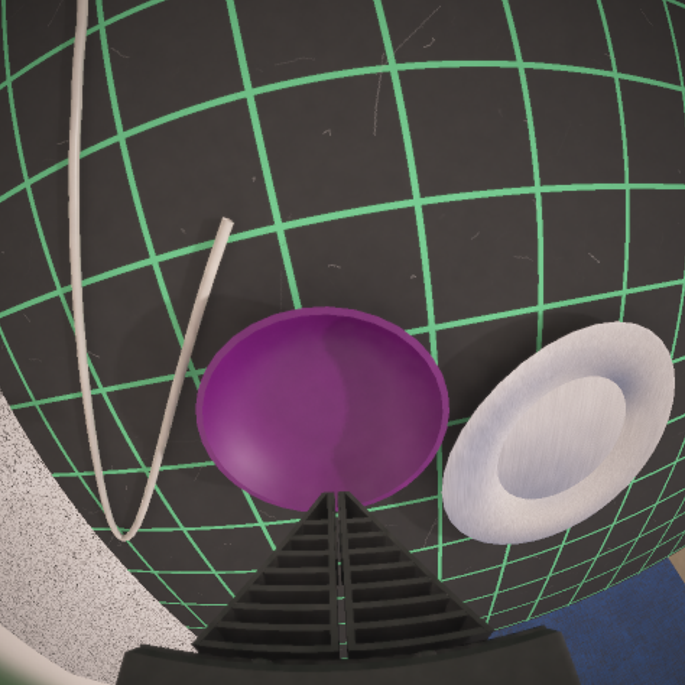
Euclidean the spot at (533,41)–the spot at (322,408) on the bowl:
8 inches.
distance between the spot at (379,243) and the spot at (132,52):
5 inches.
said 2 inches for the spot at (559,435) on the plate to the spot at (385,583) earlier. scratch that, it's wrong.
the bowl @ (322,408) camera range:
7 inches.
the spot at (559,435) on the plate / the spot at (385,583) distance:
7 inches.
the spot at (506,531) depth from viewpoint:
9 inches.
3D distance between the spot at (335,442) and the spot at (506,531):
6 inches.
